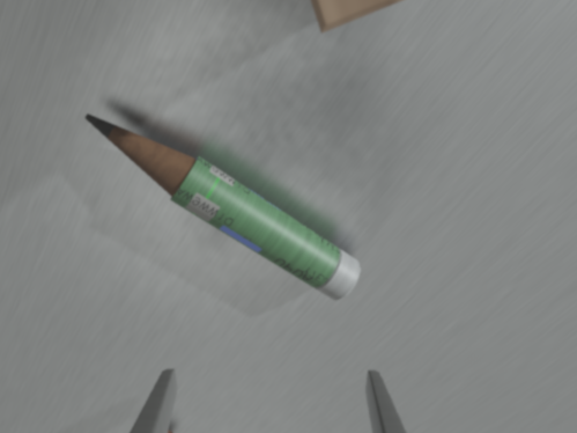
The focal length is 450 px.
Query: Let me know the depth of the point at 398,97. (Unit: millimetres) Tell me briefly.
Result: Maybe 137 millimeters.
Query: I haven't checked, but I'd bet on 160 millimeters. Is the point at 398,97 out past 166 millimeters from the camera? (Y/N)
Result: N
